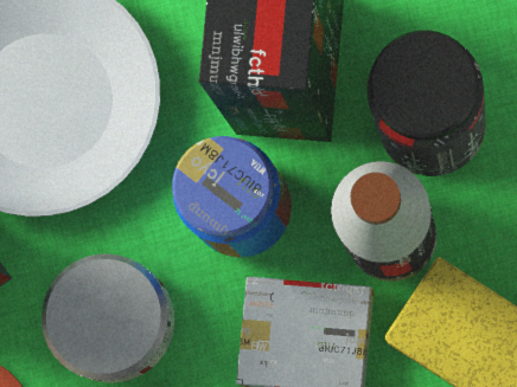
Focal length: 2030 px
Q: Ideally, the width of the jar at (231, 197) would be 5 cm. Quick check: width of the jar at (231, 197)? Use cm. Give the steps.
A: Distance from the camera ≈ 129.8 cm
Endpoints: (194, 233), (269, 158)
Span in the image = √((269 - 194)² + (233 - 158)²) = 106 px
Real span = distance from the camera × span in the image / focal length = 129.8 × 106 / 2030 = 6.8 cm
